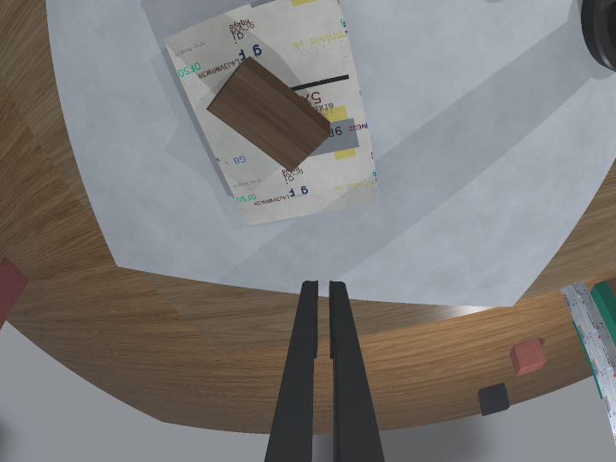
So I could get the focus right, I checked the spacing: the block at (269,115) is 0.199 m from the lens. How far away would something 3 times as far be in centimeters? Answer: 59.7 centimetres.
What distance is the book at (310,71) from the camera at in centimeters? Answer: Roughly 20.3 centimetres.
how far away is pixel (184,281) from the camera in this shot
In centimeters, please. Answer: Roughly 40.5 centimetres.
